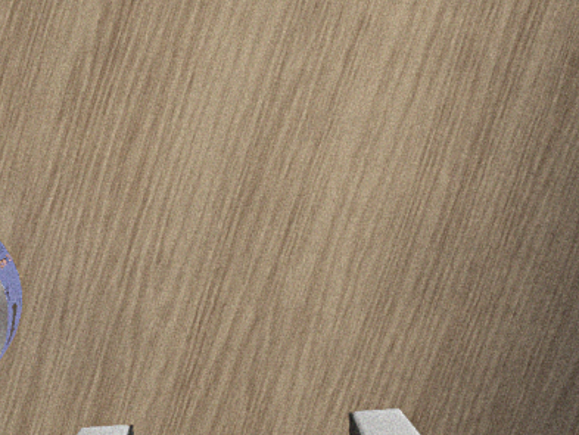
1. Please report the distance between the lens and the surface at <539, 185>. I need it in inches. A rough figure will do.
14
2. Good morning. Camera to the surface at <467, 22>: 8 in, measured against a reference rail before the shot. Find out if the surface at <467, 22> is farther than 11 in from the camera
no
